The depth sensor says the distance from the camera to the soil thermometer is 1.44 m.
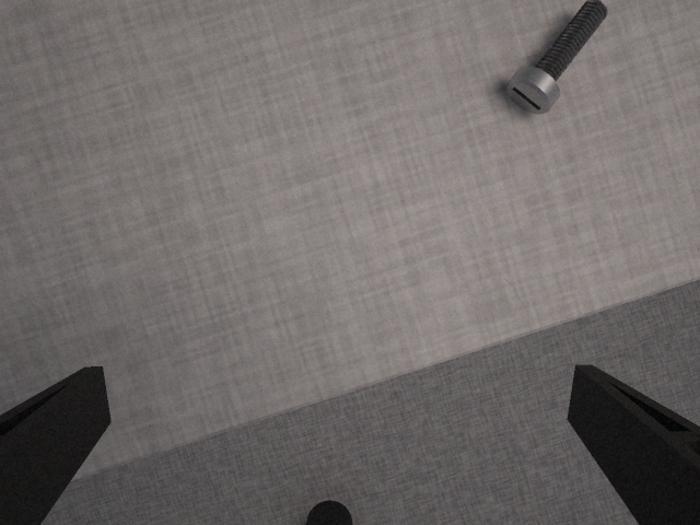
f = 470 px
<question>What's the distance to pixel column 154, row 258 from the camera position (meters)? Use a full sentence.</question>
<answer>Relative to the camera, pixel column 154, row 258 sits at a depth of 0.222 m.</answer>
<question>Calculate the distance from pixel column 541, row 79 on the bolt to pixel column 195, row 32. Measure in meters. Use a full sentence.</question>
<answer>From pixel column 541, row 79 on the bolt to pixel column 195, row 32 it is 0.16 m.</answer>
